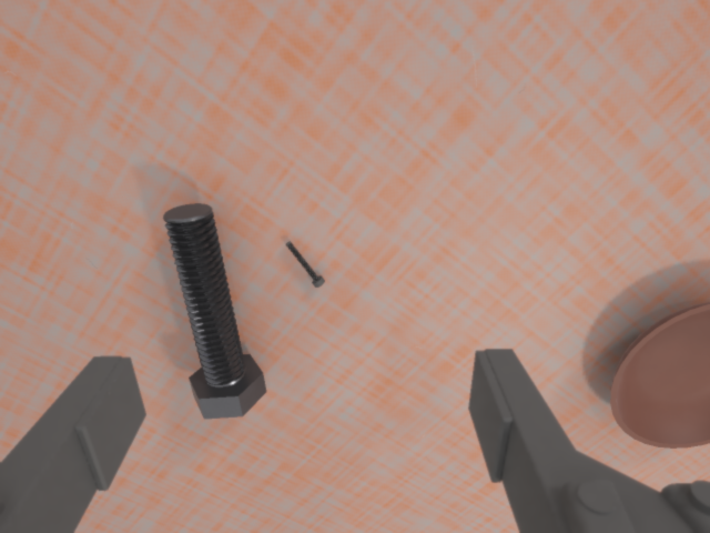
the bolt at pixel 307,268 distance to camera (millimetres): 218
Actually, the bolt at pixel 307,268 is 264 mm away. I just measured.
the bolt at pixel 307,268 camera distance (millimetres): 264
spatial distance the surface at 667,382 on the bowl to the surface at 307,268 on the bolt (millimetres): 242
